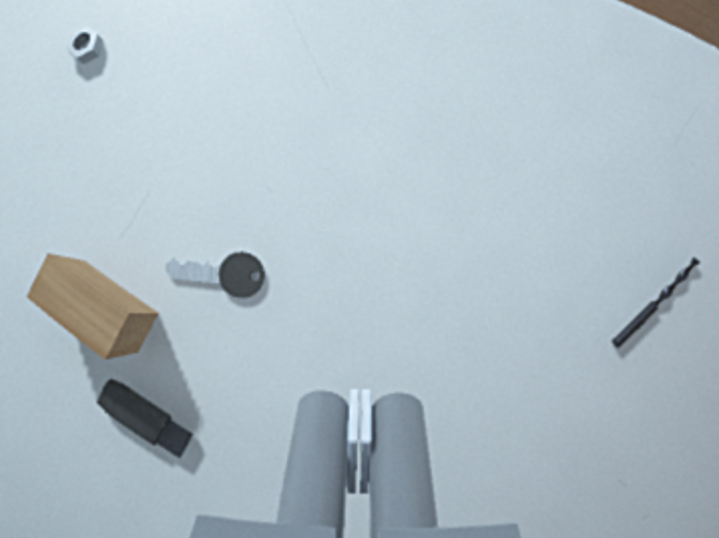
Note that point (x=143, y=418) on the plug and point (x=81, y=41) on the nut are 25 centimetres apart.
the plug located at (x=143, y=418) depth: 26 centimetres
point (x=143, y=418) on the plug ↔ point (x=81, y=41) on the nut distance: 25 centimetres
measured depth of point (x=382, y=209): 28 centimetres
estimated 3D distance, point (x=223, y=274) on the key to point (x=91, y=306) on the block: 8 centimetres
